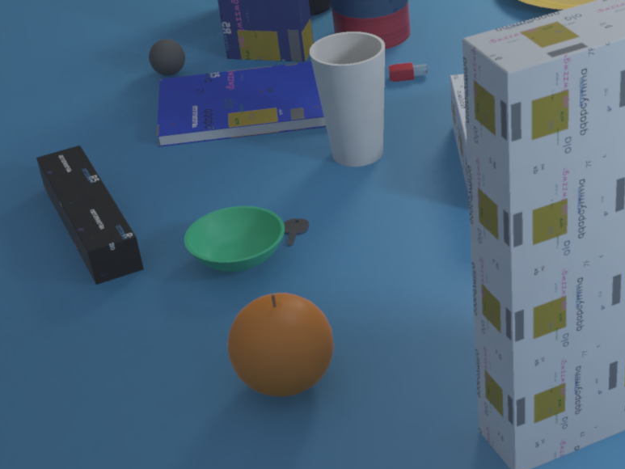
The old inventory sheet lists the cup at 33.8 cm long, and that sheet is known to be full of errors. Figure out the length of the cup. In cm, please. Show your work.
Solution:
Distance from the camera ≈ 124.2 cm
Edge pixels: (347, 32), (347, 165)
Span in the image = 165 - 32 = 133 px
Focal length ≈ 1290 px
Actual span = distance from the camera * span in the image / focal length = 124.2 * 133 / 1290 = 12.8 cm
